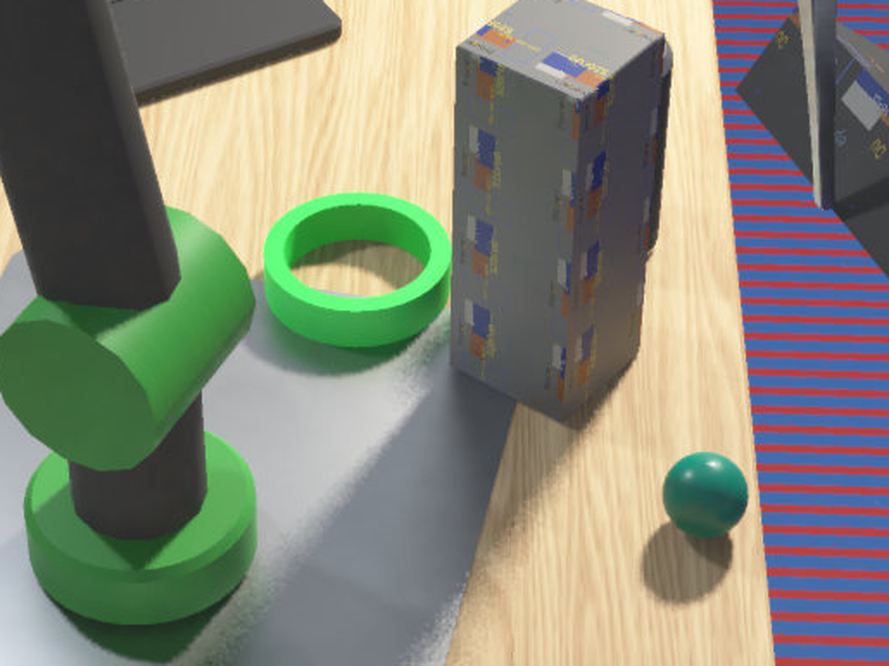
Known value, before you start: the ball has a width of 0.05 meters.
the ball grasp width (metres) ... 0.05
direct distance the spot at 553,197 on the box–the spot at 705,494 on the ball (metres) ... 0.19
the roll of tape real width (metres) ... 0.12
